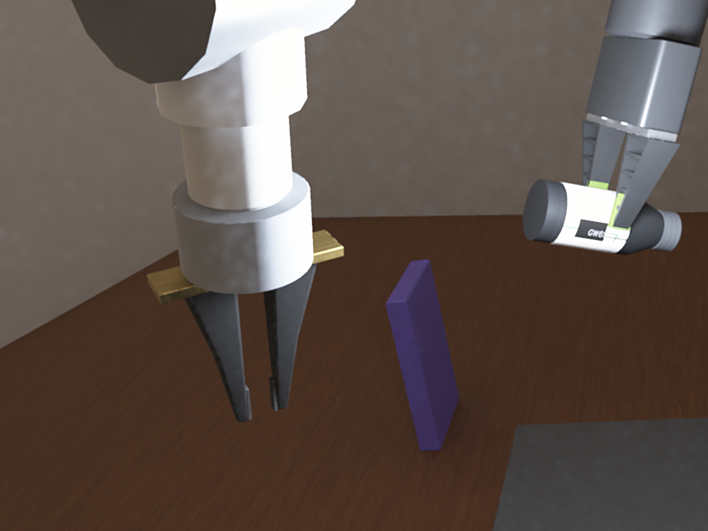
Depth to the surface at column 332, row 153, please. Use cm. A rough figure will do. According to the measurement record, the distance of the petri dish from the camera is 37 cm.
405 cm
